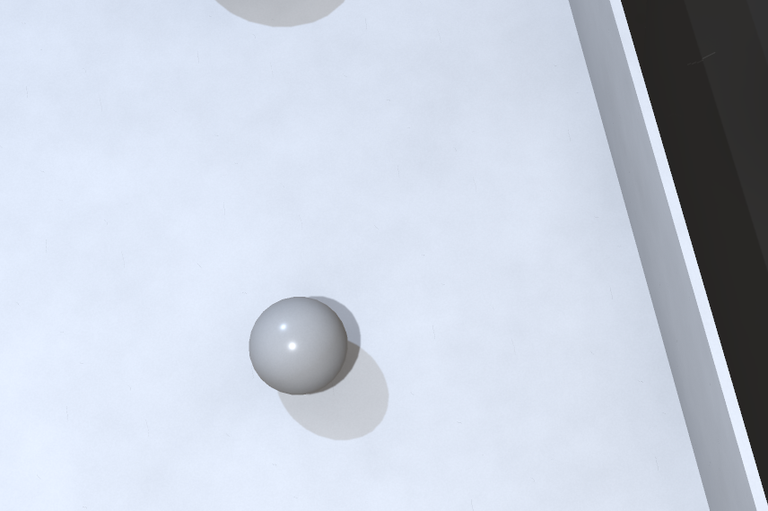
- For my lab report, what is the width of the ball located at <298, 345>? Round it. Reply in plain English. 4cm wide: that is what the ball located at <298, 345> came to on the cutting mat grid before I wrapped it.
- From what you told me, 4cm.
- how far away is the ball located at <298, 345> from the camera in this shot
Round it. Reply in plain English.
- 75cm.
